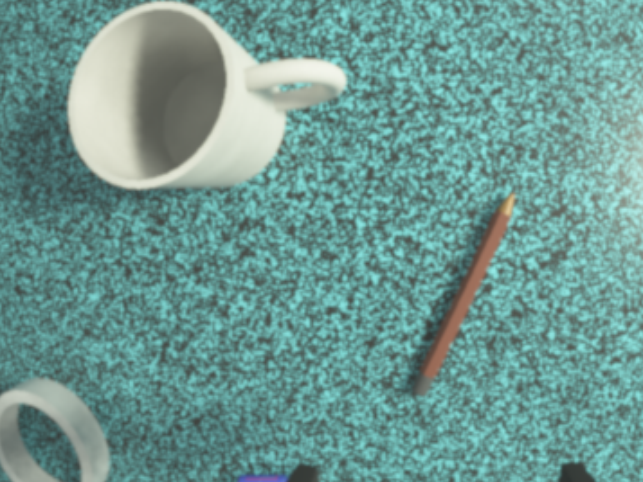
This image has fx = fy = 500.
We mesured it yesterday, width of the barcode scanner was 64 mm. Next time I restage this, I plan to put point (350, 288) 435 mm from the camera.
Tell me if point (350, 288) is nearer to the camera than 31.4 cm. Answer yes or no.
yes

